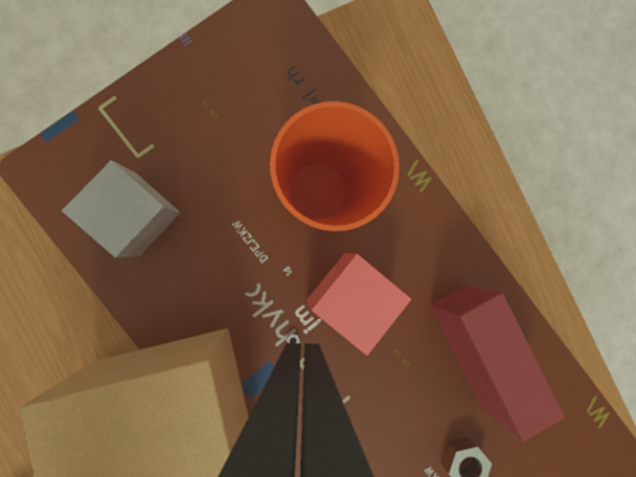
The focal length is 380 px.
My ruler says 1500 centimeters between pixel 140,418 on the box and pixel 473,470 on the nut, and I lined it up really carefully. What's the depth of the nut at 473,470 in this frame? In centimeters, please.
32.6 centimeters
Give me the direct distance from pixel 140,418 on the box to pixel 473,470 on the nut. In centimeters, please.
I think there's been a mix-up: it looks like 27.1 centimeters, not 1500 centimeters.
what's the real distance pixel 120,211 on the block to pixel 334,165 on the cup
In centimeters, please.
16.4 centimeters
